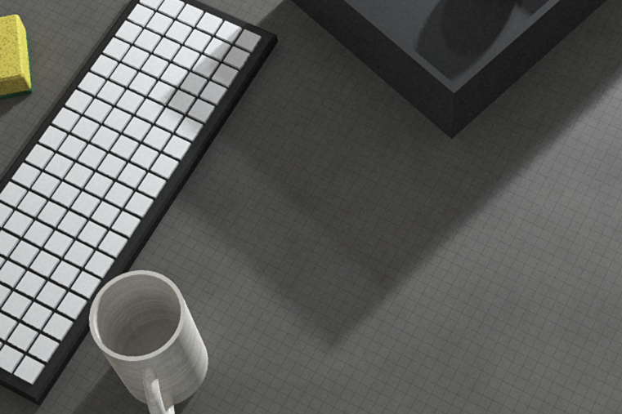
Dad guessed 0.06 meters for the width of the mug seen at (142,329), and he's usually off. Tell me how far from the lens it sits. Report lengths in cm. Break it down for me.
True size ≈ 6.3 cm
Edge pixels: (117, 372), (193, 321)
Apparent size = √((193 - 117)² + (372 - 321)²) = 92 px
Focal length ≈ 1280 px
Distance = focal length × true size / apparent size = 1280 × 6.3 / 92 = 87.7 cm
